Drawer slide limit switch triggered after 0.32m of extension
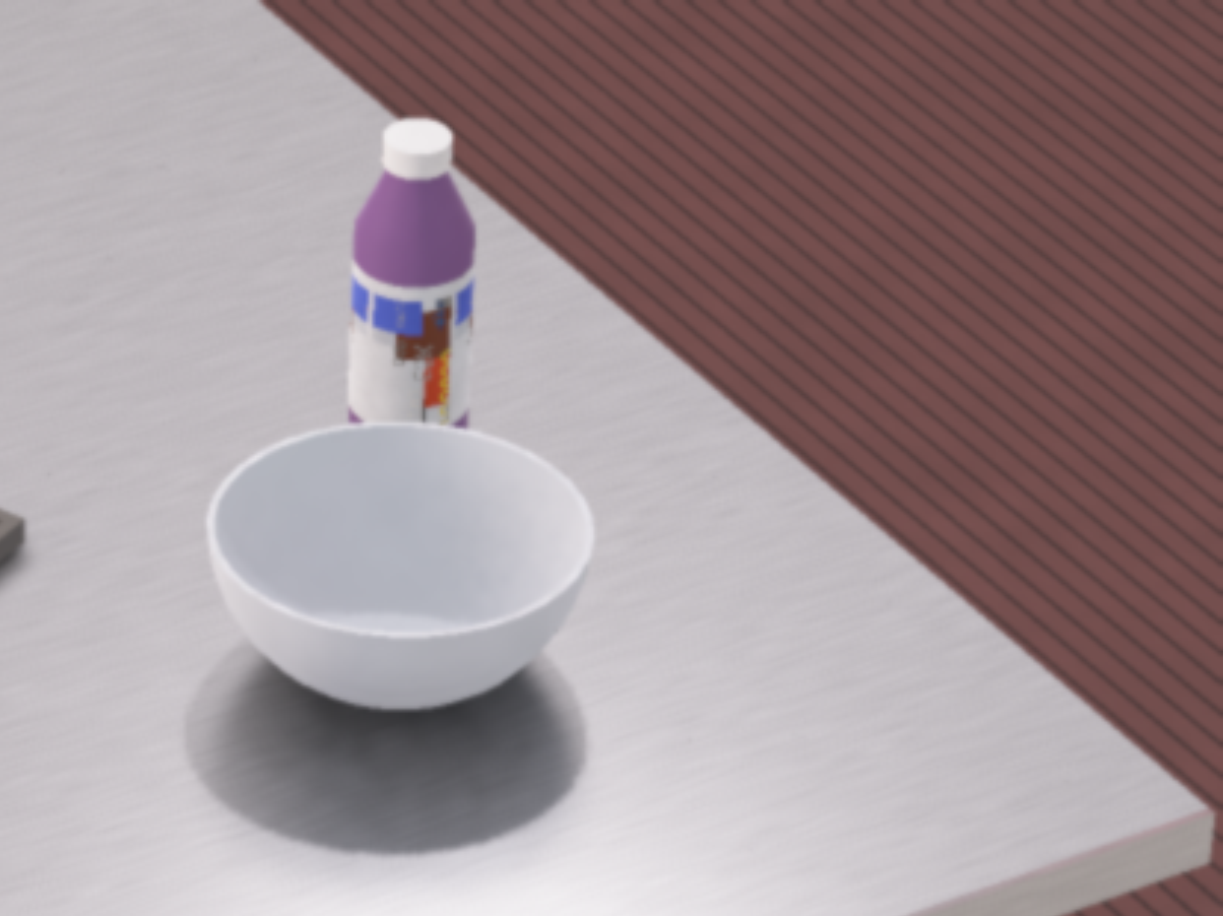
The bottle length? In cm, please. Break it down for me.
Distance from the camera ≈ 351.2 cm
Opposite edges: (408, 419), (418, 118)
Size in pixels = sqrt((418 - 408)^2 + (419 - 118)^2) = 301 px
Focal length ≈ 7910 px
True size = distance from the camera * size in pixels / focal length = 351.2 * 301 / 7910 = 13.4 cm
